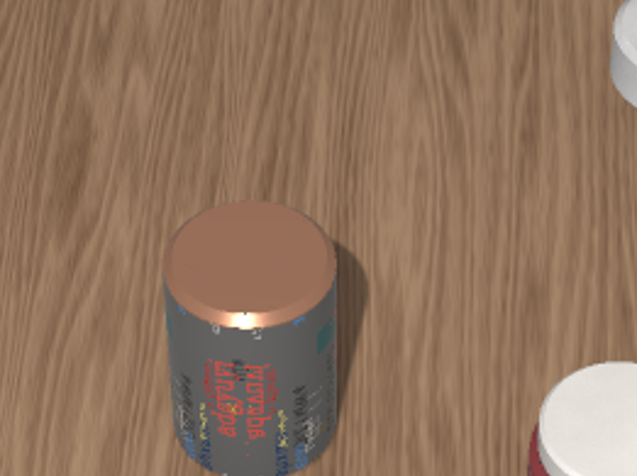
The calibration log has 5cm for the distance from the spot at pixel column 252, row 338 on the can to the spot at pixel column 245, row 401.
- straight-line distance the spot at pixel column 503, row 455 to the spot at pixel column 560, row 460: 15cm
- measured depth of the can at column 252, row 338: 138cm
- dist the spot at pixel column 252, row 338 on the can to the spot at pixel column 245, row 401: 5cm
